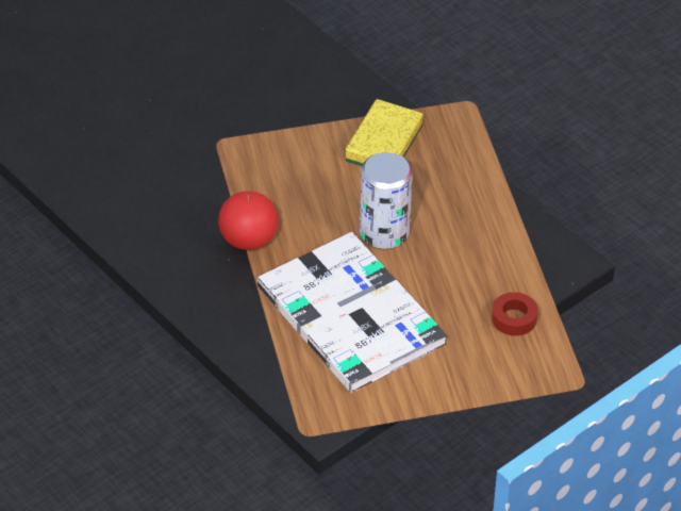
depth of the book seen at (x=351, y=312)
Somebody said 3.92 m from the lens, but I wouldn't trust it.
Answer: ~3.31 m
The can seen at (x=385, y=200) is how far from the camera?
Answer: ~3.34 m
